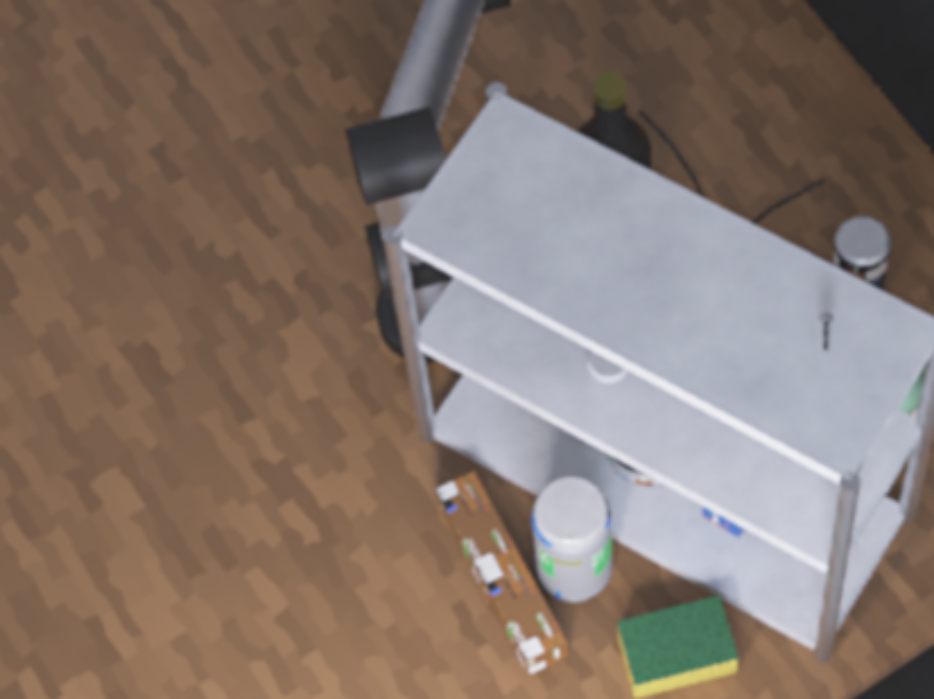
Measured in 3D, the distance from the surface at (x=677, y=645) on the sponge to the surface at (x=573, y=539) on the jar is 0.16 m.
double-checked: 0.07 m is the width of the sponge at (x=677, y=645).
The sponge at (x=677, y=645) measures 0.07 m across.
